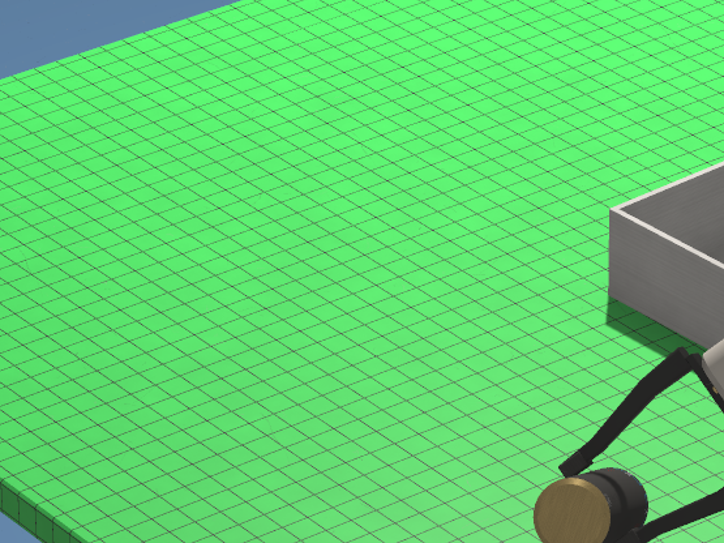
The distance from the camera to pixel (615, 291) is 3.9 metres.
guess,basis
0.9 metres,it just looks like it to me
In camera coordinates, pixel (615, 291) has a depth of 3.9 metres.
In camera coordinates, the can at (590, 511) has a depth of 3.4 metres.
